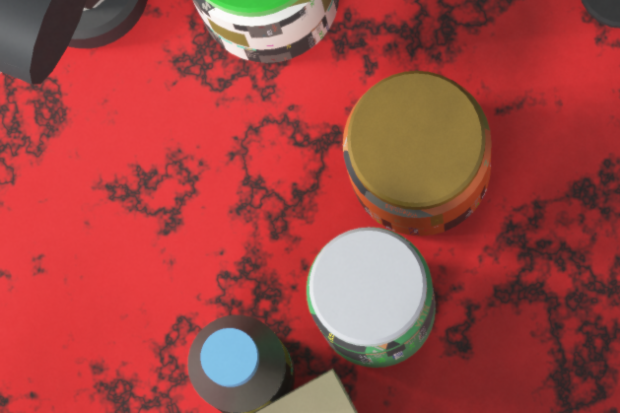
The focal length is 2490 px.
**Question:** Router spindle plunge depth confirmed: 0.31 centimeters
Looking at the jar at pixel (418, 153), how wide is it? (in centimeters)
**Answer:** 8 centimeters

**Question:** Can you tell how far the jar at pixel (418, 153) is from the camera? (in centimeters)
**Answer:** 136 centimeters

